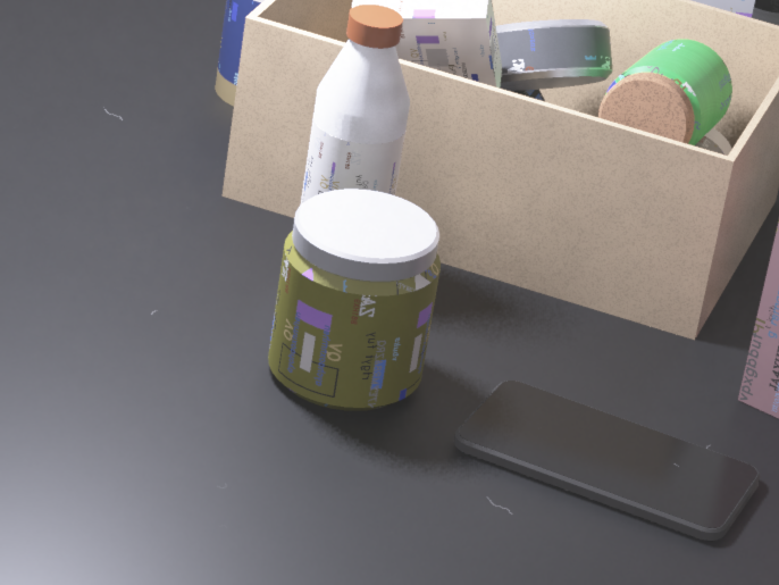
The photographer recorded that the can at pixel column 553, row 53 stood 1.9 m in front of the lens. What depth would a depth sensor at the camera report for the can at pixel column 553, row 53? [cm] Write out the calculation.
Distance ≈ 190.0 cm, as given
So the depth is 190.0 cm.
